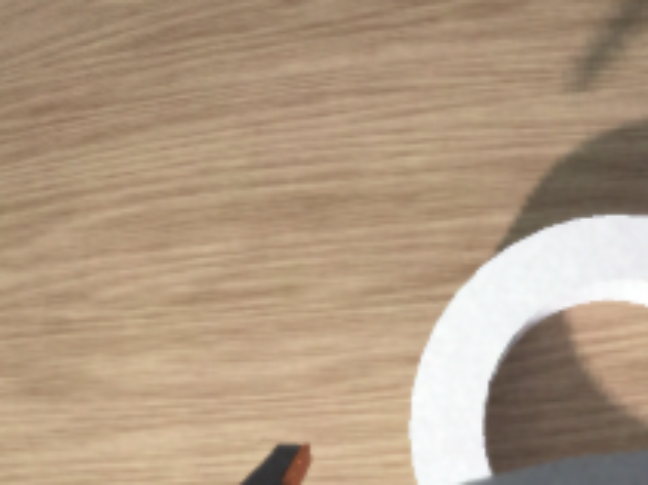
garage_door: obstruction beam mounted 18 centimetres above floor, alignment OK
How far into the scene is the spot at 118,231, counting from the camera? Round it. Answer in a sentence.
The camera sees the spot at 118,231 at a depth of 24 centimetres.

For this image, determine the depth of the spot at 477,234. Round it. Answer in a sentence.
The spot at 477,234 sits 21 centimetres from the camera.

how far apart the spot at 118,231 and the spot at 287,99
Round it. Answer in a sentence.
The spot at 118,231 and the spot at 287,99 are 7 centimetres apart.

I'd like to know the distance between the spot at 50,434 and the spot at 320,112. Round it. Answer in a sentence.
The straight-line distance between the spot at 50,434 and the spot at 320,112 is 14 centimetres.

